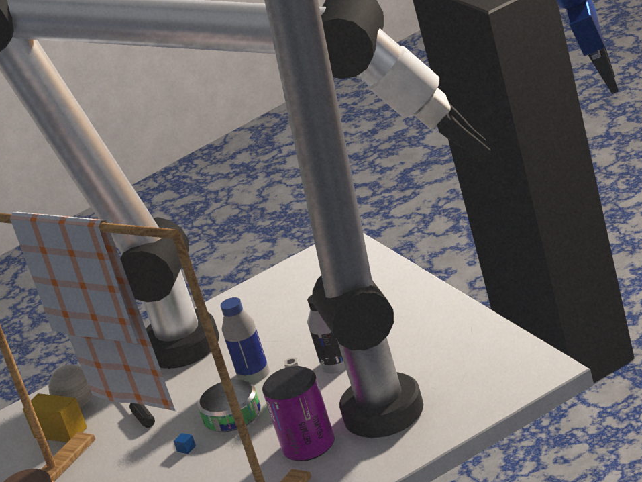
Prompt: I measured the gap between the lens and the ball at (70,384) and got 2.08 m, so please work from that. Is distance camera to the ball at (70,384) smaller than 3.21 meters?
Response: yes

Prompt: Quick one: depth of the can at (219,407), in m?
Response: The depth of the can at (219,407) is 1.99 meters.

